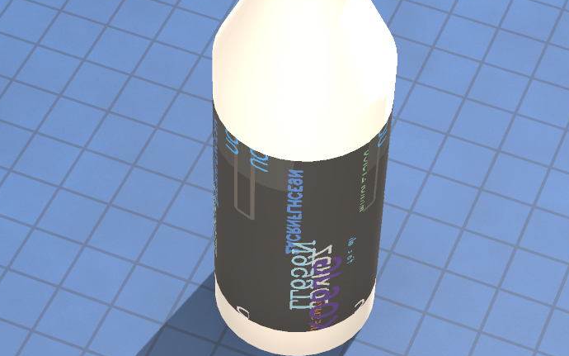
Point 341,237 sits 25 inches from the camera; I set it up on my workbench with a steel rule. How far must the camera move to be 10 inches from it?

That would be 15 inches.

